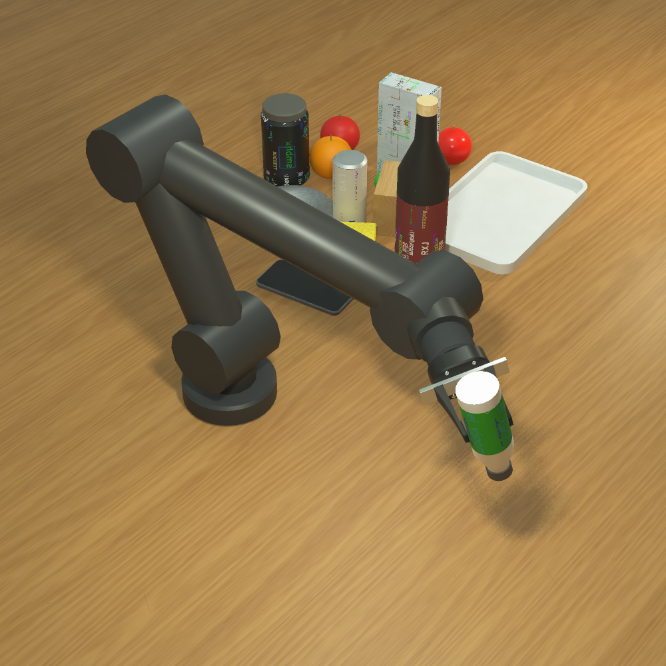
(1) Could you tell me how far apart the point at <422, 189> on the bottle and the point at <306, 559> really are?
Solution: 58 centimetres.
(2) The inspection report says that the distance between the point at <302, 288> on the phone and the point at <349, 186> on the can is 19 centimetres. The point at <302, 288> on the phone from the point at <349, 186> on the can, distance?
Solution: 19 centimetres.
